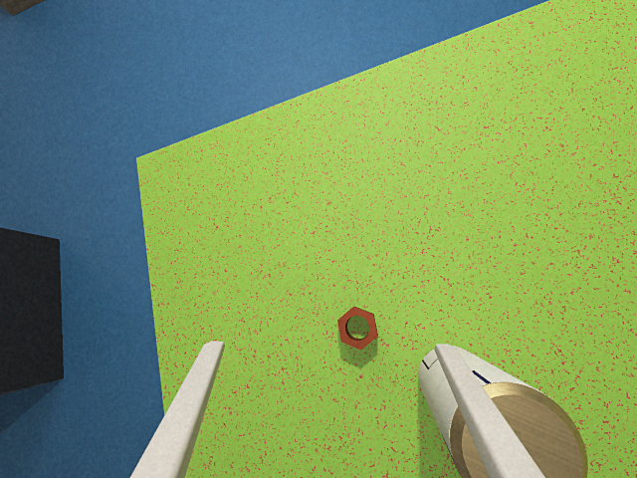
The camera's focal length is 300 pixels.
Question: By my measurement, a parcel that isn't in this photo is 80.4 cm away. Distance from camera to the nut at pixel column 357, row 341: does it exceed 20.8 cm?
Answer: yes

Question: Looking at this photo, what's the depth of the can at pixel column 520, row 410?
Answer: 12.9 cm

